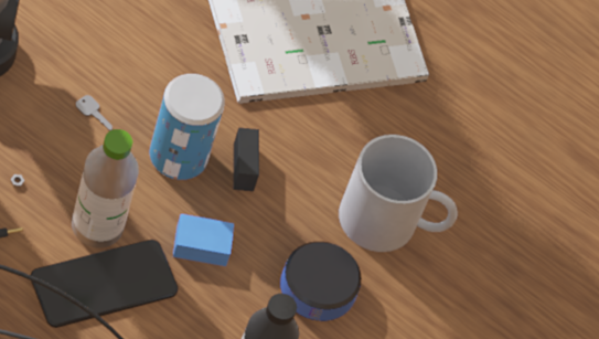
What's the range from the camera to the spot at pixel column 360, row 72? approx. 312 cm
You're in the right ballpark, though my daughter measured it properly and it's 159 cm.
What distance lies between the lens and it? 159 cm
